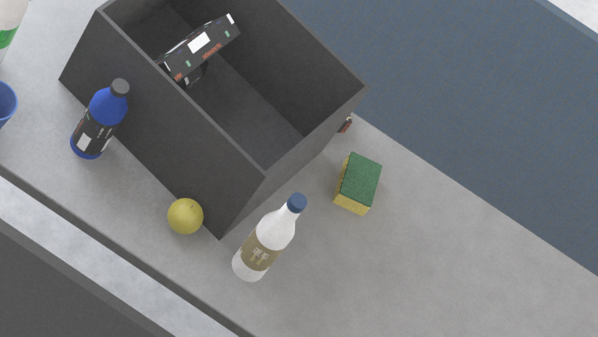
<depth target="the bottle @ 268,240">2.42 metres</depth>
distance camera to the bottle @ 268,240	2.42 metres.
